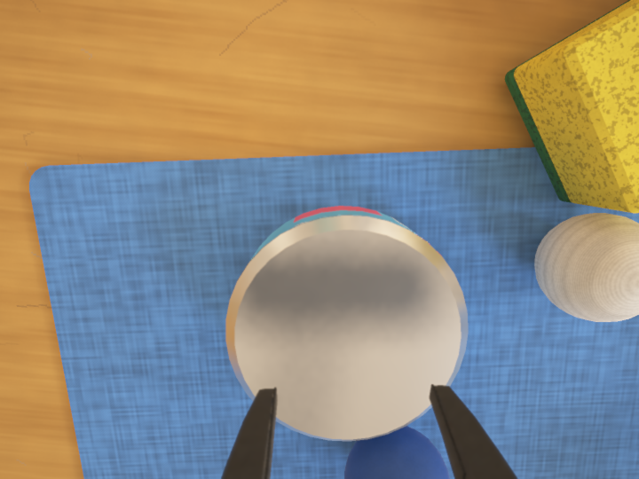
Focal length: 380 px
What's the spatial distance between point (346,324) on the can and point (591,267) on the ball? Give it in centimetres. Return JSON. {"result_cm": 8.3}
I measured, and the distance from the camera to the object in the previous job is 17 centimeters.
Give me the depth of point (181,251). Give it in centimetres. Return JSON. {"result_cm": 15.9}
